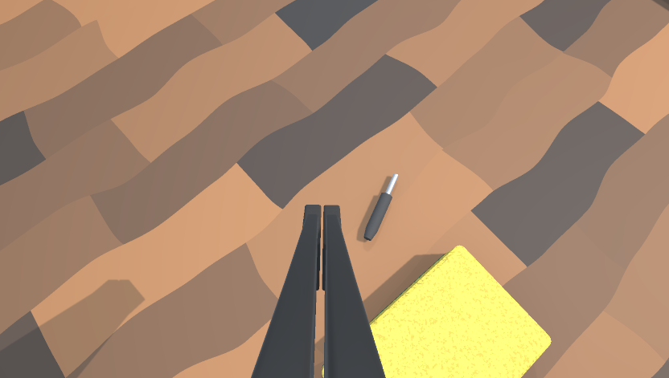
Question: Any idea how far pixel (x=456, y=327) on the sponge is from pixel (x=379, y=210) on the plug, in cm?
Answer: 8.5cm.

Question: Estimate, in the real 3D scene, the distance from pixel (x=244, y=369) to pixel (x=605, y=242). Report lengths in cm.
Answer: 25.5cm.

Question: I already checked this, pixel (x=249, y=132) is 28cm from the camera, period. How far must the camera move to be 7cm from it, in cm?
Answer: 21cm.

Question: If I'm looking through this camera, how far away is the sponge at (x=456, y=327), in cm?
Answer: 20.8cm.

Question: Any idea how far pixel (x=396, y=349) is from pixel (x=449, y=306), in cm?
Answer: 4cm.

